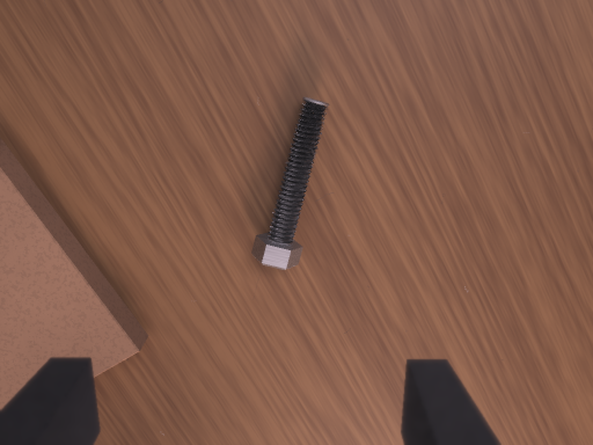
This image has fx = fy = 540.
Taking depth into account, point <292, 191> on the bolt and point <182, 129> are 75 mm apart.
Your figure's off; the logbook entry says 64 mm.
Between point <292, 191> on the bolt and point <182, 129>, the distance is 64 mm.
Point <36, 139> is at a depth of 269 mm.
